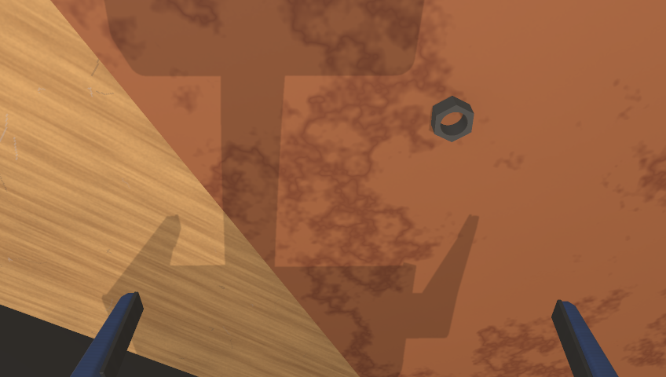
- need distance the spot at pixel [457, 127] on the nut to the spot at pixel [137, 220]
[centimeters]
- 9.8 cm
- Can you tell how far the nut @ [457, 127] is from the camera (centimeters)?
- 13.9 cm
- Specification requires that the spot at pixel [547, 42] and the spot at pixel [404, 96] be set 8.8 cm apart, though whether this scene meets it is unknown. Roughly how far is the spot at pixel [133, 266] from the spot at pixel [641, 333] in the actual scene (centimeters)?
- 18.8 cm
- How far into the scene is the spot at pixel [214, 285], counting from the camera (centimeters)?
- 18 cm
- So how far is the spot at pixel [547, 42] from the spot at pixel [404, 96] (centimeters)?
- 3.6 cm
